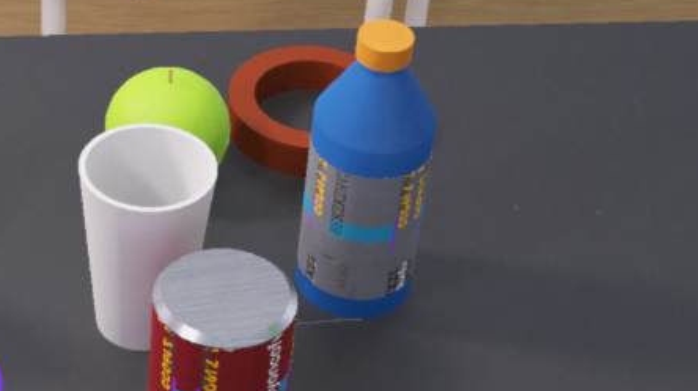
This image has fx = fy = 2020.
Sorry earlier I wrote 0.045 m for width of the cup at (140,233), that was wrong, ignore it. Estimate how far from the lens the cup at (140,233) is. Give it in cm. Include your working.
True size ≈ 6.3 cm
Opposite edges: (87, 237), (203, 237)
Apparent size = 203 - 87 = 116 px
Depth = focal length · true size / apparent size = 2020 · 6.3 / 116 = 109.7 cm
